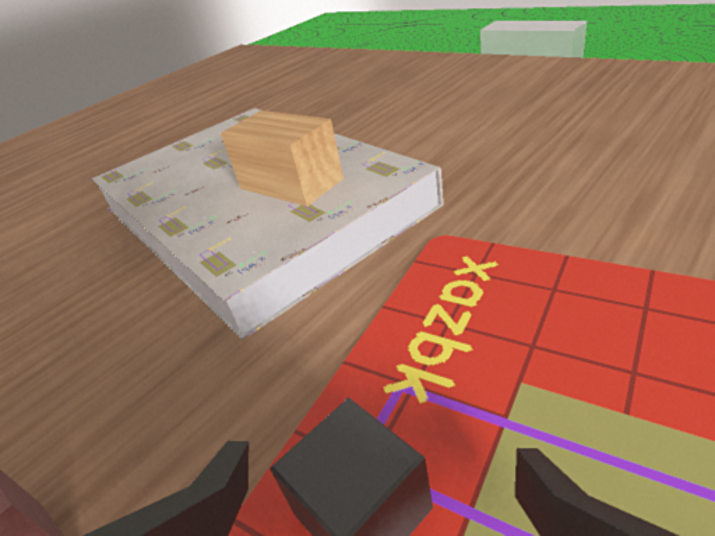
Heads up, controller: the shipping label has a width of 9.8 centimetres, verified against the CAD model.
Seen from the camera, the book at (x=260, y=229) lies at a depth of 25.8 centimetres.
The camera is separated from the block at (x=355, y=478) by 13.2 centimetres.
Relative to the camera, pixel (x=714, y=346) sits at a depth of 18.2 centimetres.
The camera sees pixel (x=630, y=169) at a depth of 28.9 centimetres.
